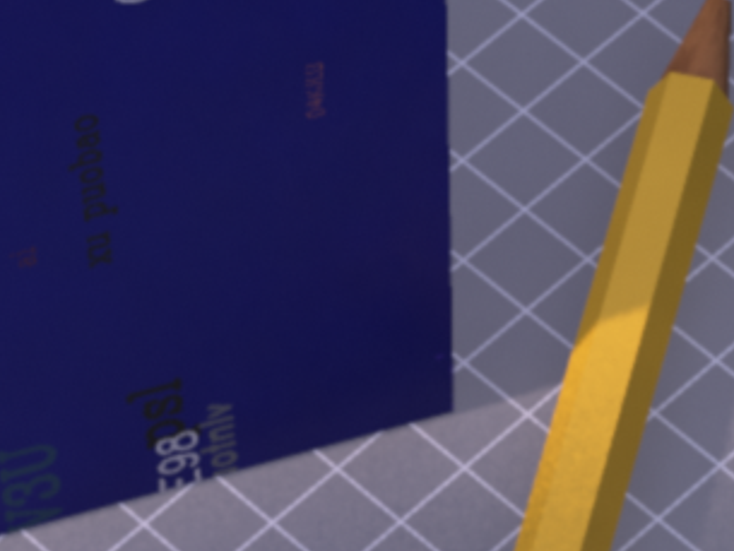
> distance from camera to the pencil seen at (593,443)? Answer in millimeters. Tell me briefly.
683 mm.
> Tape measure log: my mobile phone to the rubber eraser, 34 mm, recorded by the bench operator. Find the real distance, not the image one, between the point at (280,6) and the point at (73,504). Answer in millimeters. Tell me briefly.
About 87 mm apart.
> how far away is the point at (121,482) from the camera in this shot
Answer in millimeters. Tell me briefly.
About 688 mm from the camera.
